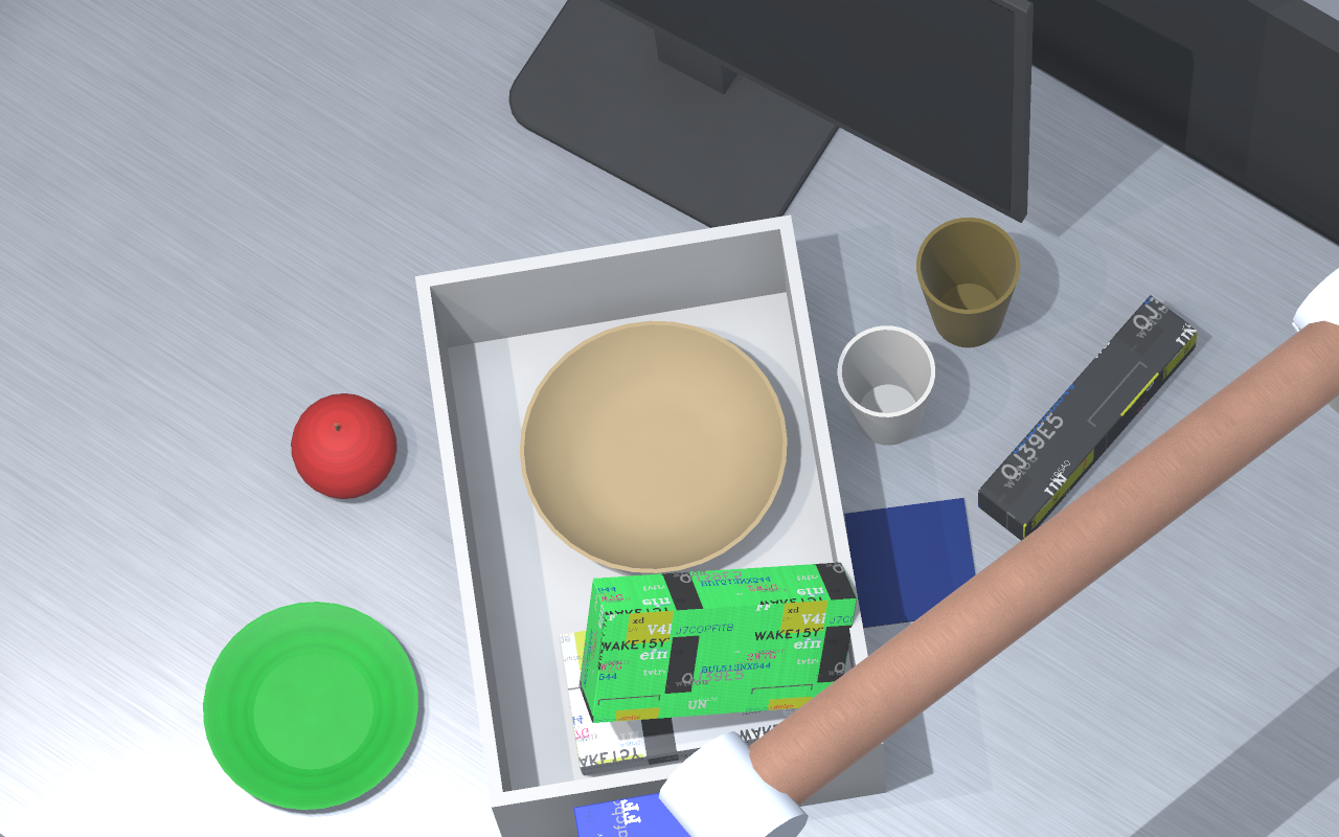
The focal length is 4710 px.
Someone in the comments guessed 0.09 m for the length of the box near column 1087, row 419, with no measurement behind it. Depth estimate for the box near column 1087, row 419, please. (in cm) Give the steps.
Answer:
Actual size ≈ 19.3 cm
Opposite edges: (996, 521), (1177, 315)
Apparent size = √((1177 - 996)² + (521 - 315)²) = 274 px
Distance = focal length · actual size / apparent size = 4710 · 19.3 / 274 = 331.8 cm
